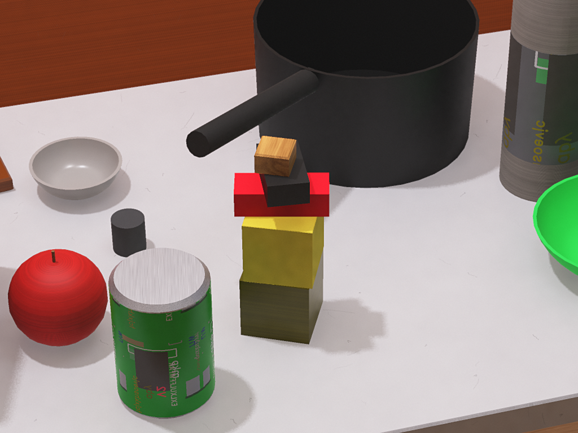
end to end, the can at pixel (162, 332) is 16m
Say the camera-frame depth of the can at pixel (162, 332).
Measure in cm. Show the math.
16m can't be right, so I'll go by the picture.
Real span ≈ 12.7 cm
Edge pixels: (158, 248), (165, 418)
Span in the image = √((165 - 158)² + (418 - 248)²) = 170 px
Focal length ≈ 1750 px
Depth = focal length · real span / span in the image = 1750 · 12.7 / 170 = 130.7 cm
